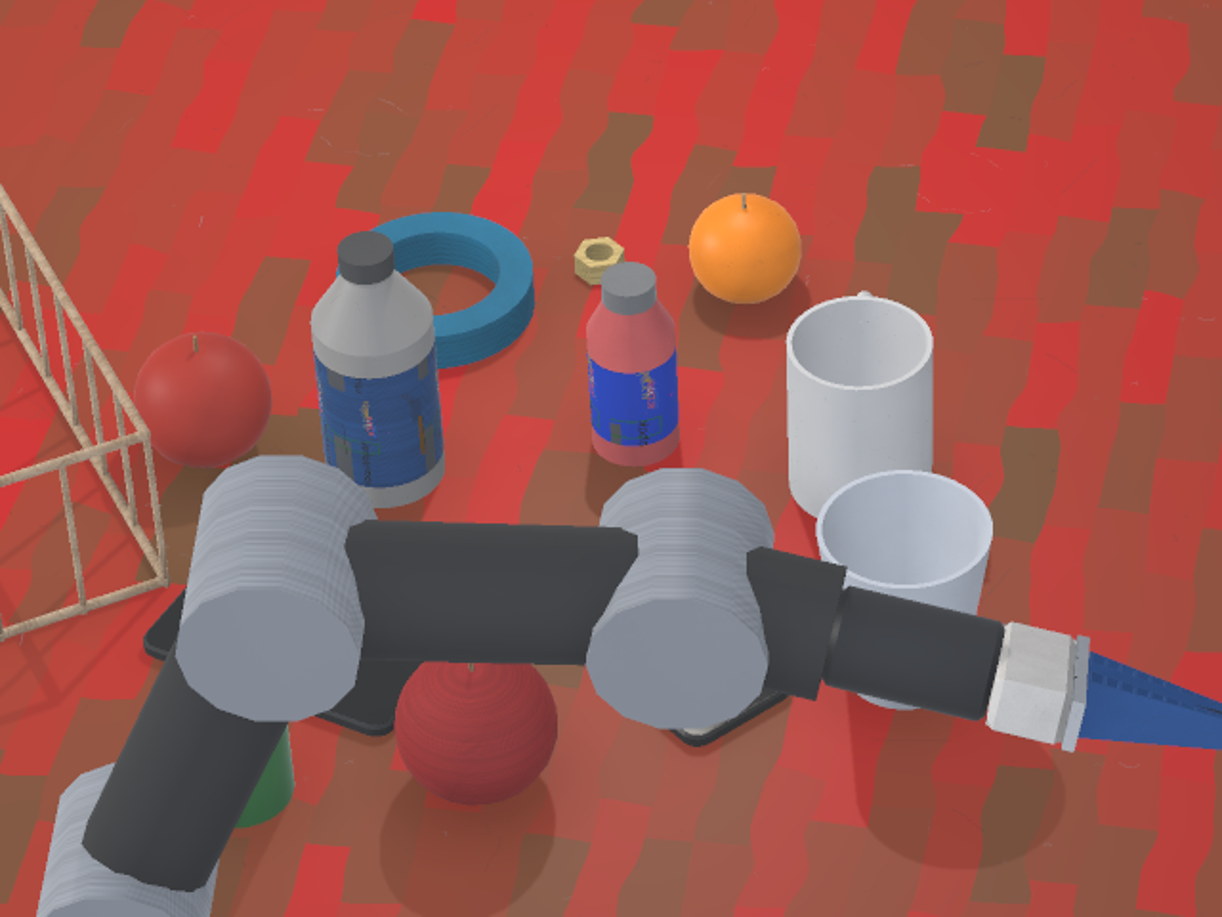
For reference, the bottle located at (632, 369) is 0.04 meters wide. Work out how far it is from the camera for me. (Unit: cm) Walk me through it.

Actual span ≈ 4.0 cm (given)
Opposite edges: (589, 366), (675, 361)
Span in the image = √((675 - 589)² + (366 - 361)²) = 86 px
Focal length ≈ 4750 px
Depth = focal length × actual span / span in the image = 4750 × 4.0 / 86 = 220.9 cm
